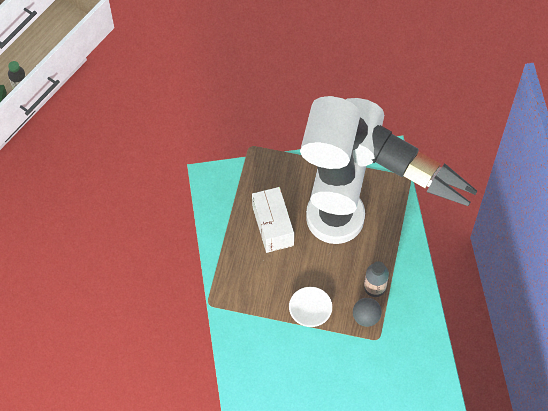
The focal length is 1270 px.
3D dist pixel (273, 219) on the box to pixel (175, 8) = 1.44 m
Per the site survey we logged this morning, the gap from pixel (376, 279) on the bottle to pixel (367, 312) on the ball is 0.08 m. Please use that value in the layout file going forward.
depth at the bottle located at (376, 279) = 3 m
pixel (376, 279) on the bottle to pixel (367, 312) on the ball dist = 0.08 m
